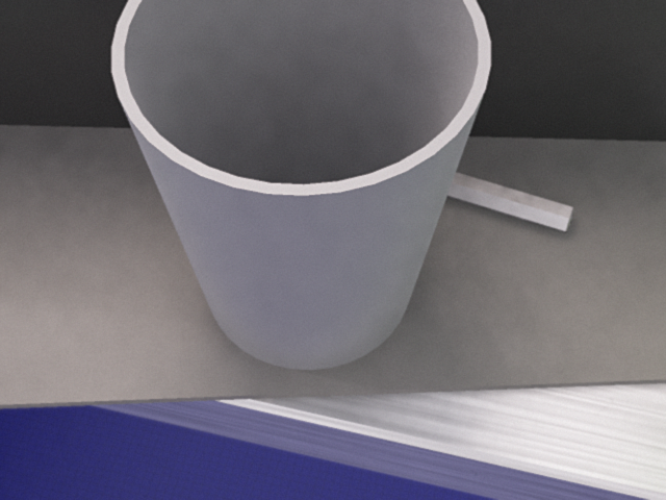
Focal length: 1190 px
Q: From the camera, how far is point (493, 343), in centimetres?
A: Roughly 36 cm.
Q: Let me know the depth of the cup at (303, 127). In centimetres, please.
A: Roughly 36.3 cm.
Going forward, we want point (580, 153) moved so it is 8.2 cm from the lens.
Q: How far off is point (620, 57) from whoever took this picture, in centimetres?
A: Roughly 37.2 cm.
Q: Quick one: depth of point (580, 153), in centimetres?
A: Roughly 40.2 cm.
